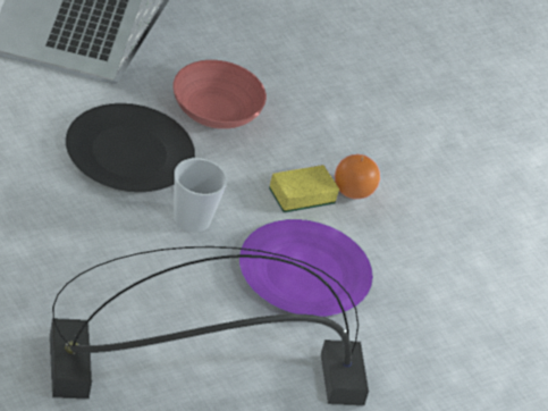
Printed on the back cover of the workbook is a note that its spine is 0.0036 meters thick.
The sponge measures 0.07 meters across.
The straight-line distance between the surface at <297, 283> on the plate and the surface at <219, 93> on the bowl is 0.46 meters.
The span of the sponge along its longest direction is 0.11 meters.
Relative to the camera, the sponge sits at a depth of 4.05 meters.
